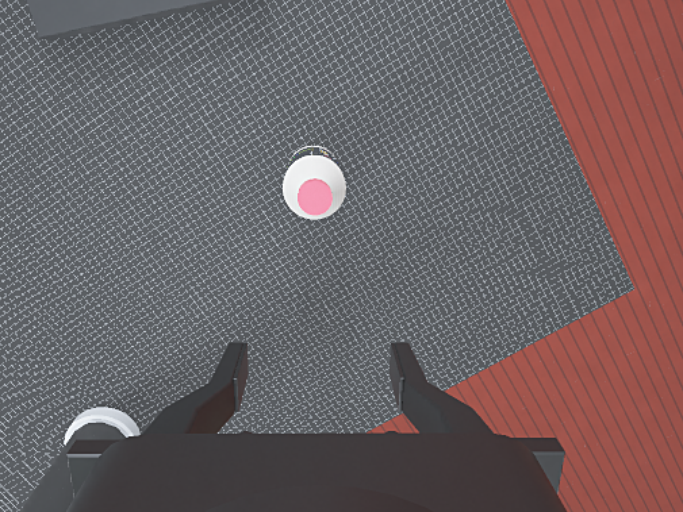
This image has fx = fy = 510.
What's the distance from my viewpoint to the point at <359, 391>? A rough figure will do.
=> Approx. 0.67 metres.
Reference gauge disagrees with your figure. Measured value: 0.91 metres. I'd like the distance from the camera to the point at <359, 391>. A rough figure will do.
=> 0.91 metres.
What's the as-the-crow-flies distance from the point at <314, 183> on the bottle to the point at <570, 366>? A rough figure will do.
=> Approx. 1.94 metres.
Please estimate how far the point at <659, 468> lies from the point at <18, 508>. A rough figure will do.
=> Approx. 2.53 metres.
